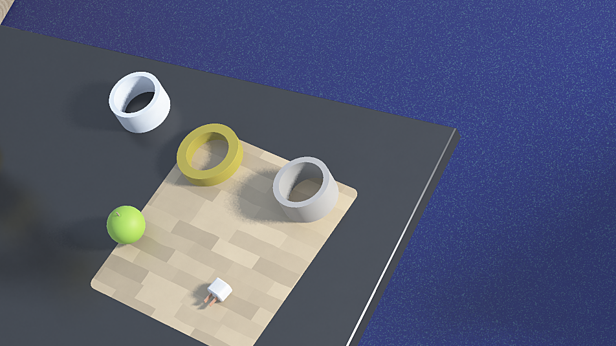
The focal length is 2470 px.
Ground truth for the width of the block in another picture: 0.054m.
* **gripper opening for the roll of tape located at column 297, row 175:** 0.09m
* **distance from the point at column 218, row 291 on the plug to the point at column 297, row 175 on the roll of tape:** 0.24m
